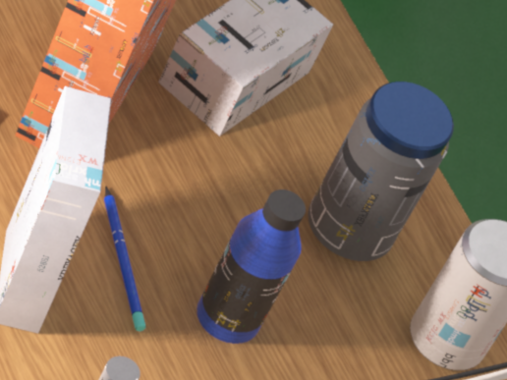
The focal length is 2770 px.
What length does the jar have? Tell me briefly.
Along its longest axis, the jar measures 0.16 m.
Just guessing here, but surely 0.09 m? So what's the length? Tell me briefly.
The span of the jar along its longest direction is 0.16 m.
